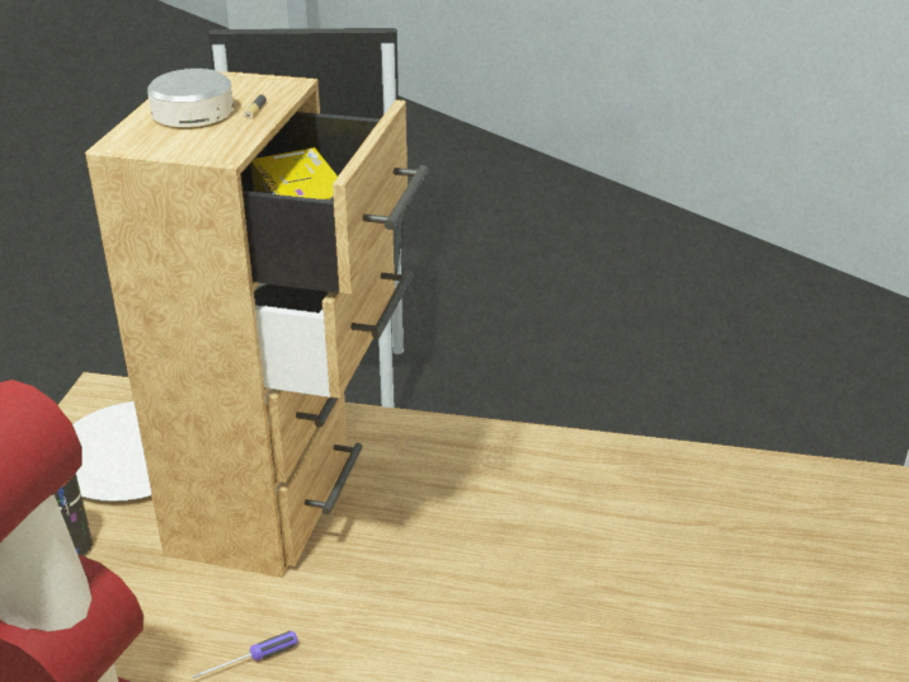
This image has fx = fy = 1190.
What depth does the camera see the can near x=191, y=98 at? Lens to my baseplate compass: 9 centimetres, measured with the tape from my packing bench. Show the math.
Physical size ≈ 8.2 cm
Edges: (151, 104), (231, 93)
Apparent size = √((231 − 151)² + (104 − 93)²) = 81 px
Distance = focal length × physical size ÷ apparent size = 1190 × 8.2 ÷ 81 = 120.5 cm
